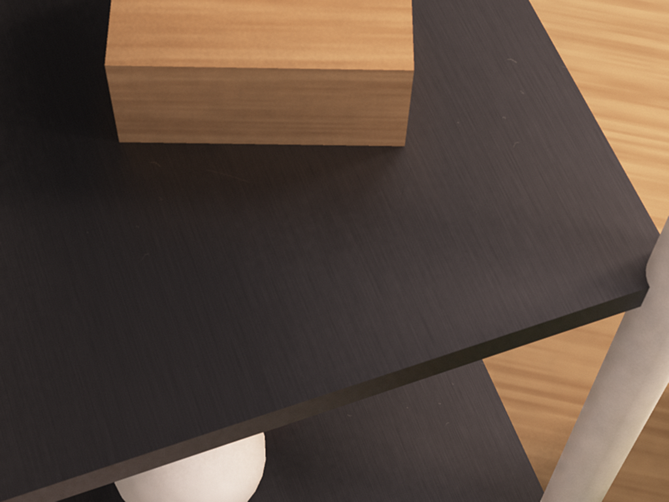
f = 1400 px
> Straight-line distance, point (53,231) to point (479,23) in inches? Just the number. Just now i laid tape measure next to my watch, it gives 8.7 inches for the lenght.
5.3
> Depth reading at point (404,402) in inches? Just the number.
22
